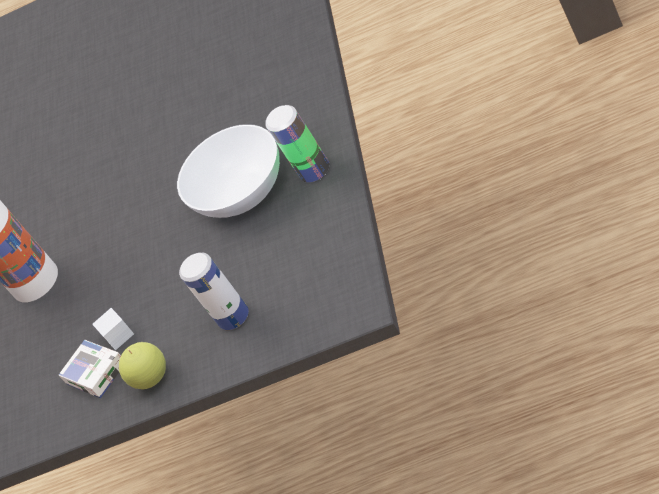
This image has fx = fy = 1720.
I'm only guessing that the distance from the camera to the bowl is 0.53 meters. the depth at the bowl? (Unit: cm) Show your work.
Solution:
Physical span ≈ 17.4 cm
Edges: (193, 209), (269, 133)
Span in the image = sqrt((269 - 193)^2 + (209 - 133)^2) = 107 px
Distance from the camera = focal length * physical span / span in the image = 1720 * 17.4 / 107 = 279.7 cm
